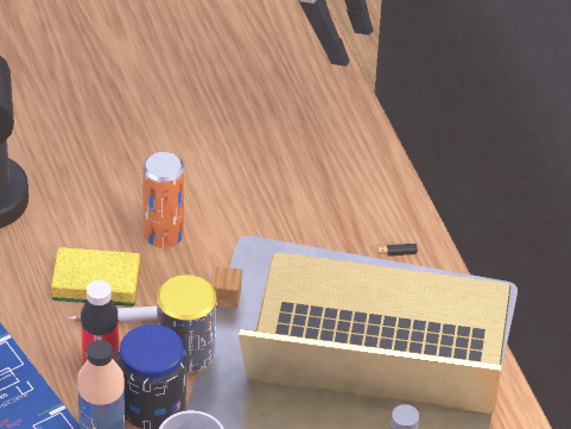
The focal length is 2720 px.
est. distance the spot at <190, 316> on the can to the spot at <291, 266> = 0.24 meters
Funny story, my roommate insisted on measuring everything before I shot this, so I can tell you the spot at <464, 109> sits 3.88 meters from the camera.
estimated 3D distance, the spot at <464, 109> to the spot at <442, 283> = 0.7 meters
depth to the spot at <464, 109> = 3.88 meters
